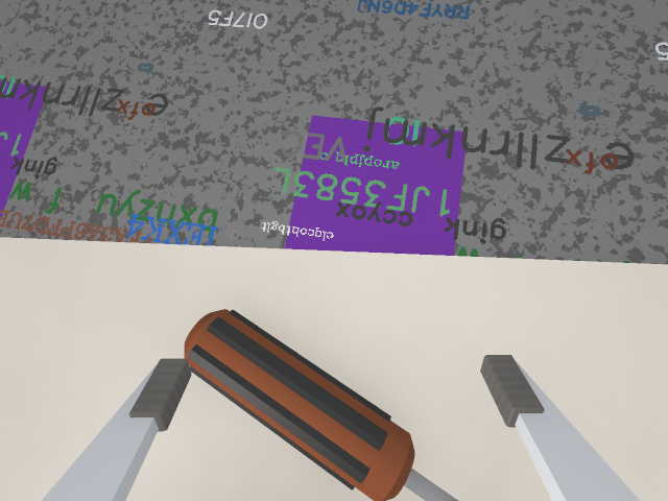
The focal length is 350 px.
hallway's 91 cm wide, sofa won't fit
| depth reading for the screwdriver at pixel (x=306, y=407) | 10 cm. |
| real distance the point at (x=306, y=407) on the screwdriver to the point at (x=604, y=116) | 15 cm. |
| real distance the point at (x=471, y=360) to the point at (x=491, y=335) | 1 cm. |
